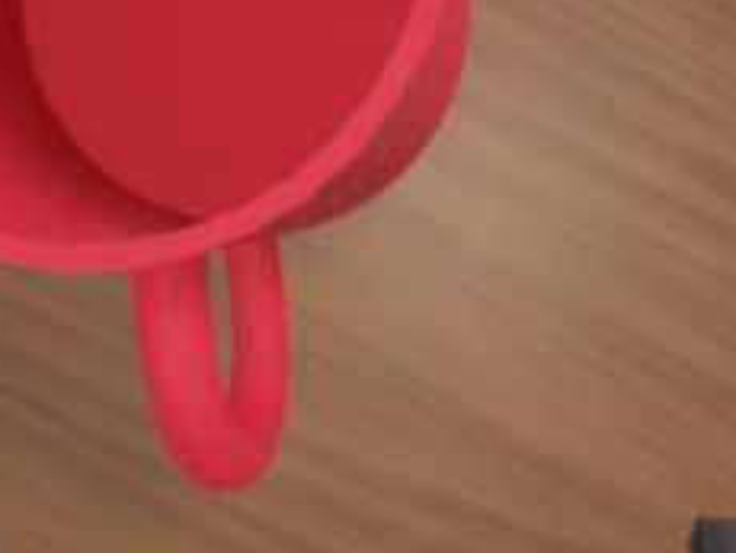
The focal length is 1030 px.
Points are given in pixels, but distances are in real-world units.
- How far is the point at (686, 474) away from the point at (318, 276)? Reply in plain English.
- approx 8.3 cm
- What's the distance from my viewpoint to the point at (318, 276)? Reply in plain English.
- It's roughly 20.6 cm from the lens.
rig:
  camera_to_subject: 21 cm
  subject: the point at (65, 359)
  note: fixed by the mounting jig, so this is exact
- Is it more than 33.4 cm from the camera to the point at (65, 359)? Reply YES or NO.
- NO
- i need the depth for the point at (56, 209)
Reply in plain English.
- The depth is 15.5 cm.
